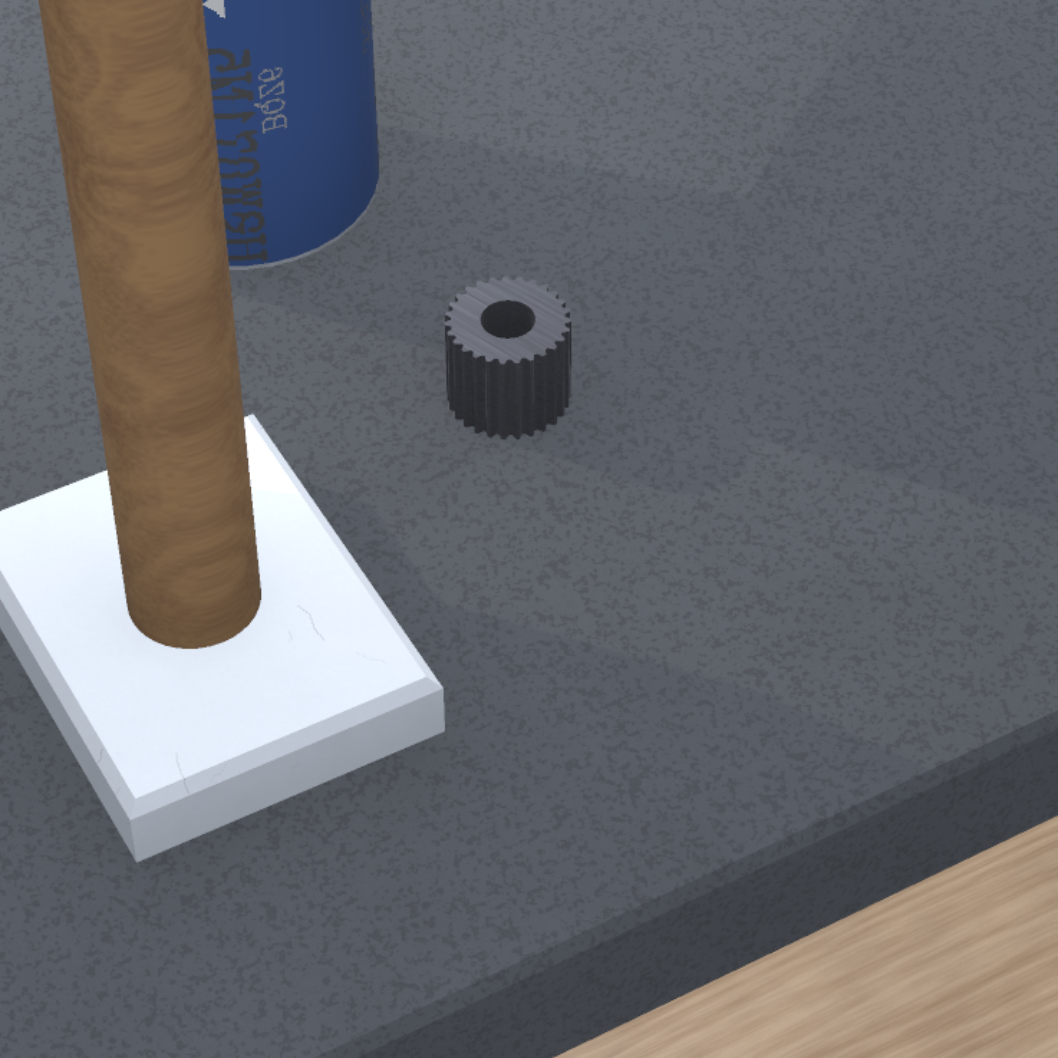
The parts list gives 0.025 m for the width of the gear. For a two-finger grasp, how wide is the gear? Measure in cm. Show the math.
Physical size = 2.5 cm, as given
There's nothing to calculate: the width is 2.5 cm.
